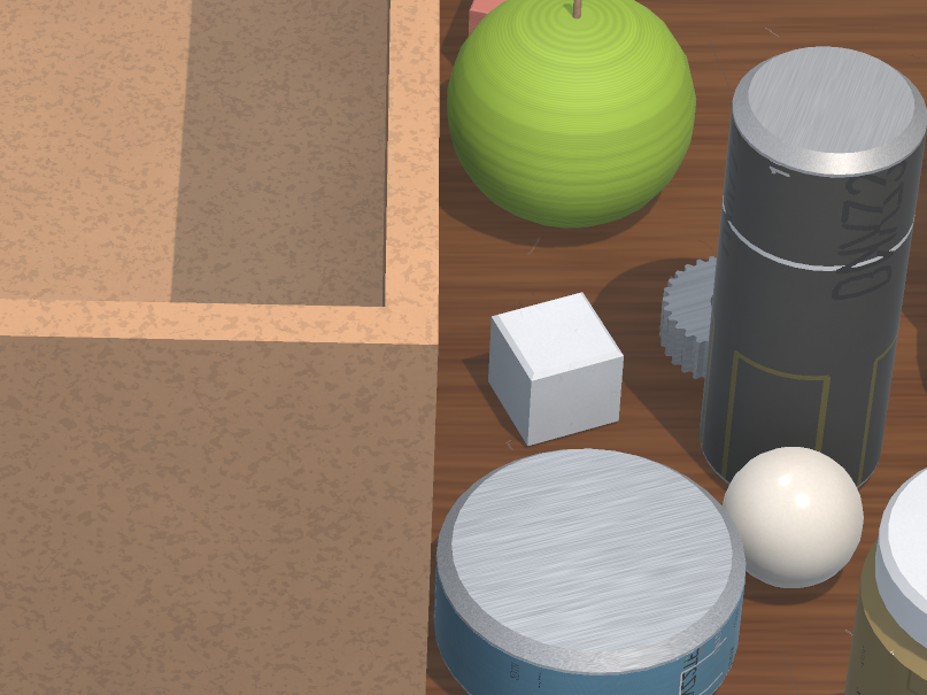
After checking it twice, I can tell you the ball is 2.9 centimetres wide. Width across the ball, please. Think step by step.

Physical size = 2.9 cm (as stated)
There's nothing to calculate: the width is 2.9 cm.
